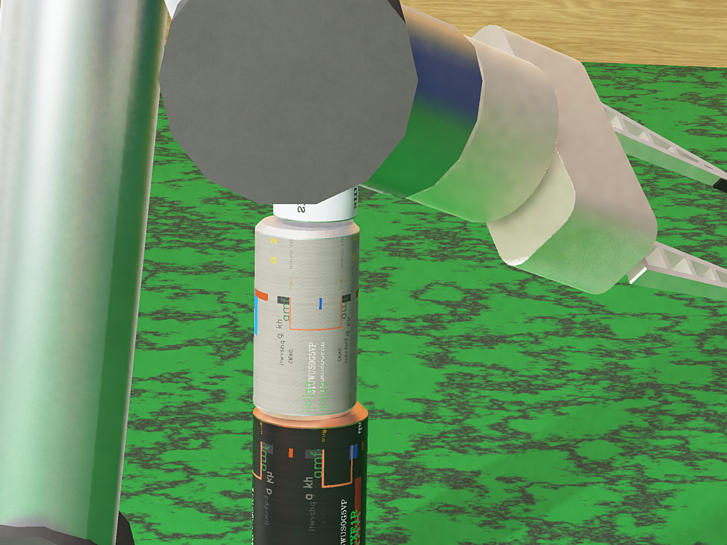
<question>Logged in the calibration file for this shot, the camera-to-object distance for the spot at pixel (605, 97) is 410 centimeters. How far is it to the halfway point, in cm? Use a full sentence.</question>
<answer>That comes to 205 centimeters.</answer>
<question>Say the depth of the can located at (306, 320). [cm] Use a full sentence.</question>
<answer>Relative to the camera, the can located at (306, 320) sits at a depth of 175.6 centimeters.</answer>
